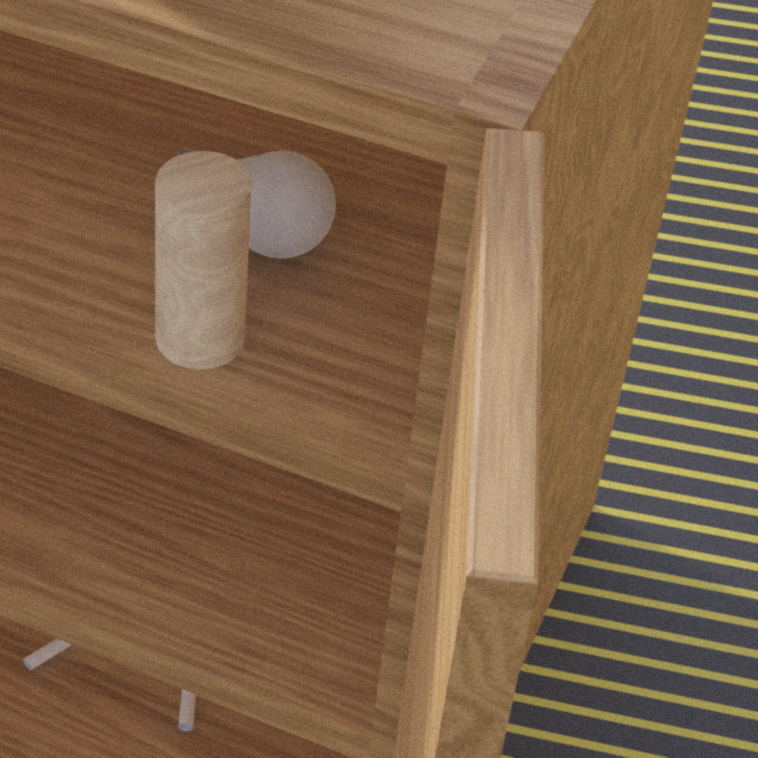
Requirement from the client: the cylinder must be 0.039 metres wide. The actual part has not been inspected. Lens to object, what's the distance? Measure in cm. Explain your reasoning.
True span ≈ 2.7 cm
Edge pixels: (156, 260), (247, 260)
Apparent span = 247 - 156 = 91 px
Focal length ≈ 2070 px
Distance = focal length · true span / apparent span = 2070 · 2.7 / 91 = 61.4 cm
